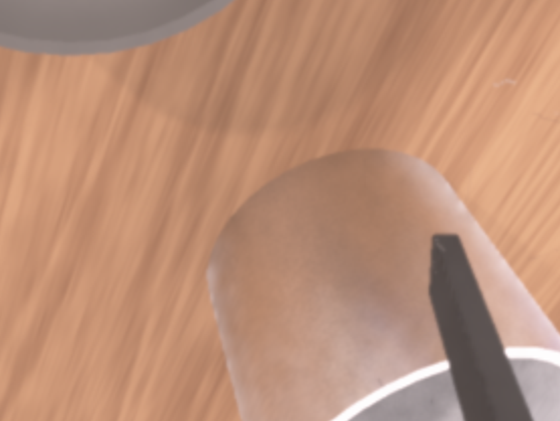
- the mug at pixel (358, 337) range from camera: 167mm
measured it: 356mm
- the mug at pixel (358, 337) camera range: 356mm
